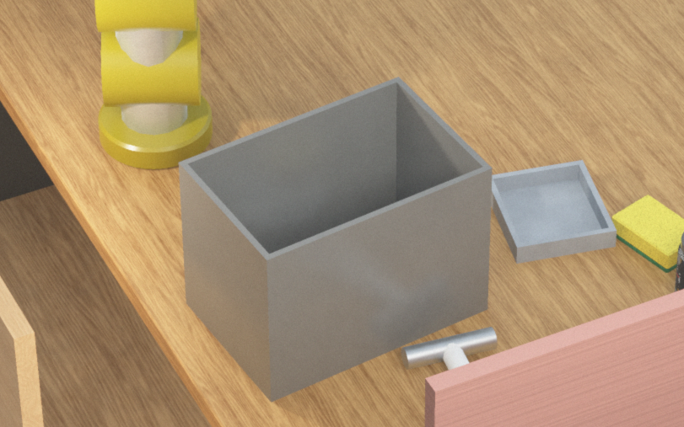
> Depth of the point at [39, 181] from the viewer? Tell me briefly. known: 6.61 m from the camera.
The depth at the point at [39, 181] is 6.61 m.
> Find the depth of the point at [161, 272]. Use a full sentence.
The camera is separated from the point at [161, 272] by 5.12 m.
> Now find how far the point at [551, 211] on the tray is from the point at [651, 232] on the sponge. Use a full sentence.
As the crow flies, the point at [651, 232] on the sponge to the point at [551, 211] on the tray is 0.19 m.
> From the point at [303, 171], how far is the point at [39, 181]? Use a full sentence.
The vector from the point at [303, 171] to the point at [39, 181] has a length of 1.7 m.
